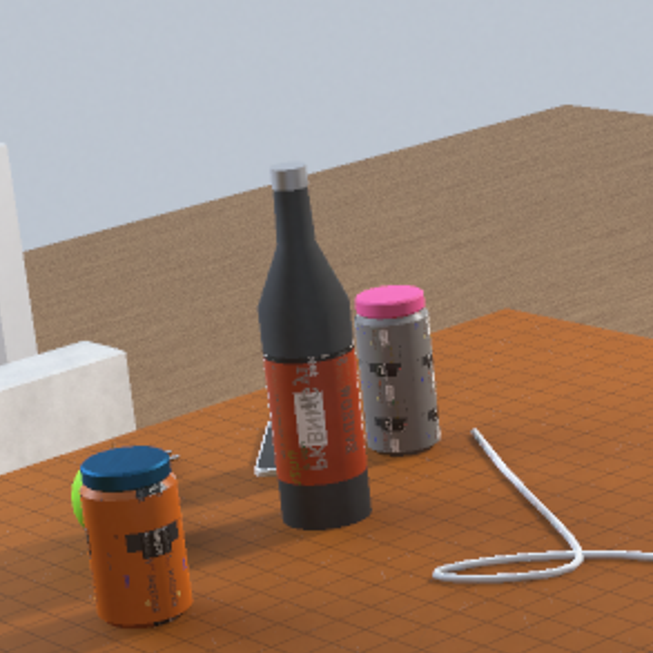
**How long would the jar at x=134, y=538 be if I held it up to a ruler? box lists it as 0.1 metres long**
0.1 metres

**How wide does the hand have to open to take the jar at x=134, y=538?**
0.05 metres

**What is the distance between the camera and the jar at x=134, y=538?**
1.48 metres

